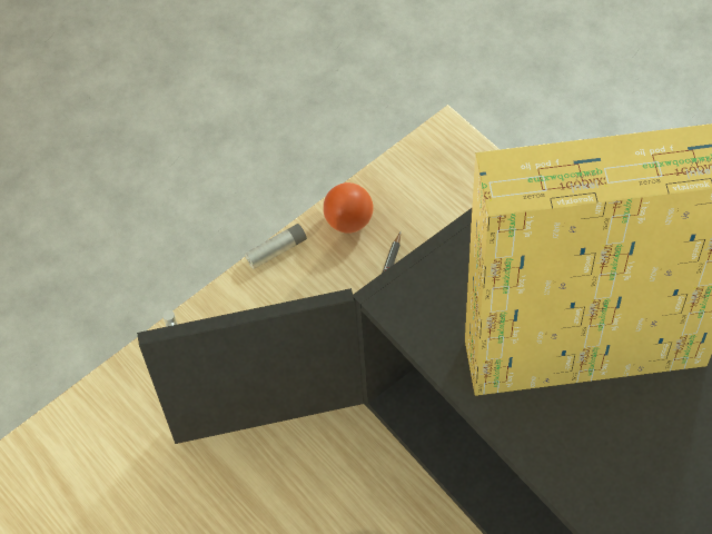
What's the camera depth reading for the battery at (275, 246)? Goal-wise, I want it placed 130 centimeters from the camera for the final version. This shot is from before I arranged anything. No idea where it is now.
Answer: Around 160.9 centimeters.
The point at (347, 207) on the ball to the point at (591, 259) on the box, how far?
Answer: Approximately 53.7 centimeters.
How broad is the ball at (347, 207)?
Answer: Close to 5.5 centimeters.
